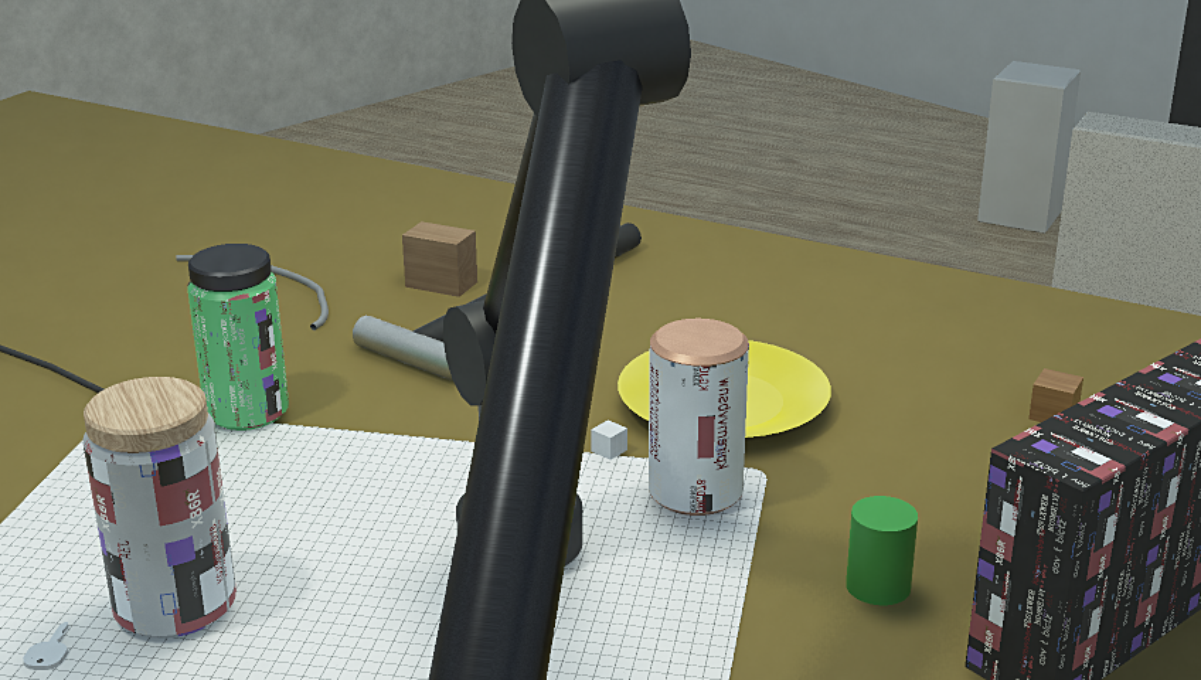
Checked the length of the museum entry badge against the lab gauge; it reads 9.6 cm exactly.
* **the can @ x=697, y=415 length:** 13 cm.
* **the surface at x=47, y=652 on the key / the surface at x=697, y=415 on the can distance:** 43 cm.
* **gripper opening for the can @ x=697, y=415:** 6 cm.
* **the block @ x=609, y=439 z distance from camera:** 113 cm.
